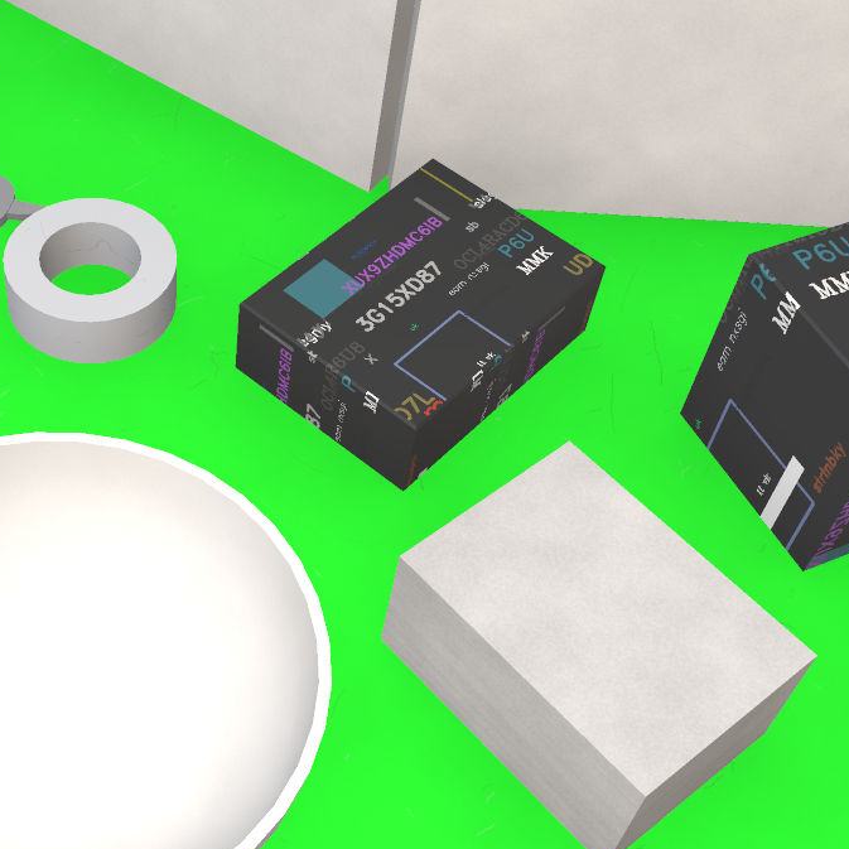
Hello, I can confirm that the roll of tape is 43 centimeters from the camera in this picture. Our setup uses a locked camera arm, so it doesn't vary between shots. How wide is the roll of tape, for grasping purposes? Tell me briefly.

4.5 centimeters wide.

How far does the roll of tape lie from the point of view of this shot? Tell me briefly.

43 centimeters from the camera.

